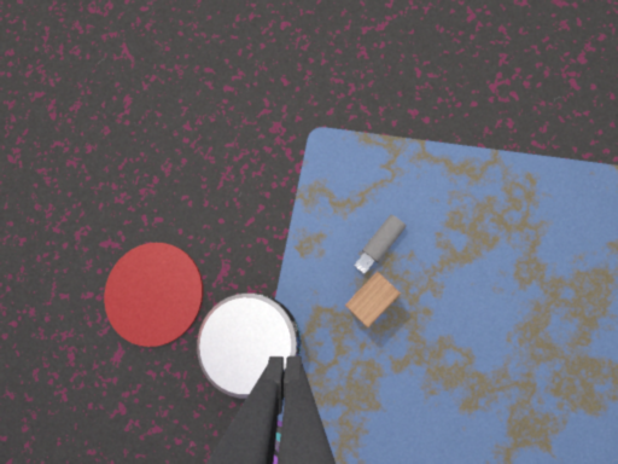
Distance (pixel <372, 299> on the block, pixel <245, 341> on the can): 11 centimeters
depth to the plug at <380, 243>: 38.2 centimeters
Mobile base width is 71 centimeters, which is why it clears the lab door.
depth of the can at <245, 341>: 36.1 centimeters
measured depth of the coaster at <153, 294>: 41.2 centimeters
